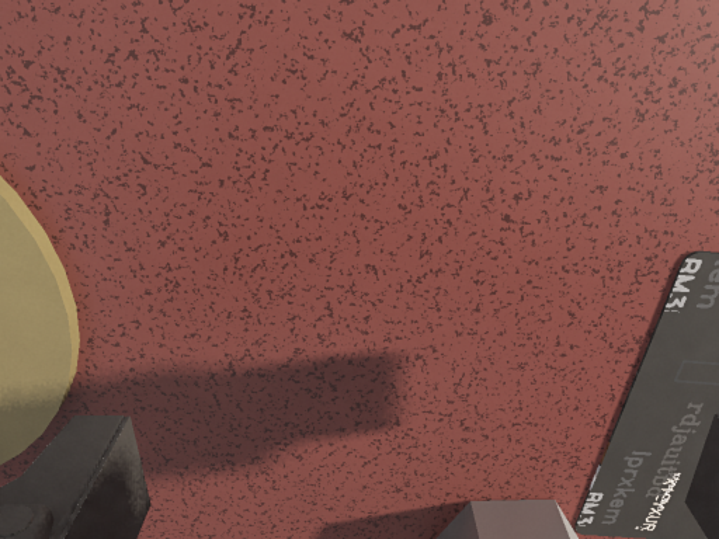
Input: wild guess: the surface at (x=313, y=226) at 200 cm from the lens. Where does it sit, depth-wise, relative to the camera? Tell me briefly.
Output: The distance from the camera to the surface at (x=313, y=226) is 11.4 cm.
